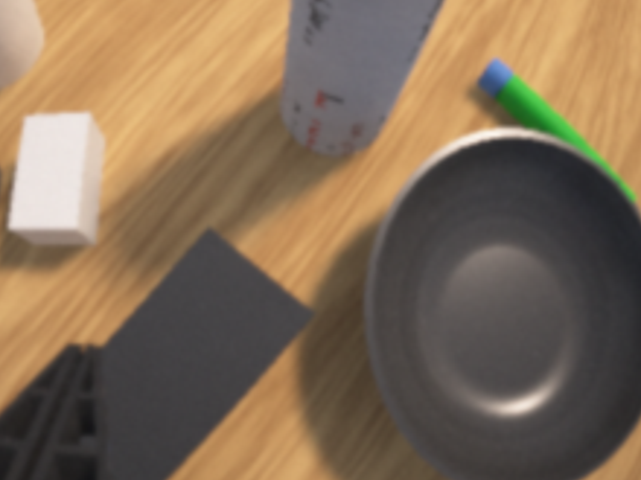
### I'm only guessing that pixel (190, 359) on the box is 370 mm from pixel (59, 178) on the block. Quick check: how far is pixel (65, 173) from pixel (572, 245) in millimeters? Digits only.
244

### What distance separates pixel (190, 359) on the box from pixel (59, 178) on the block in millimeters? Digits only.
109

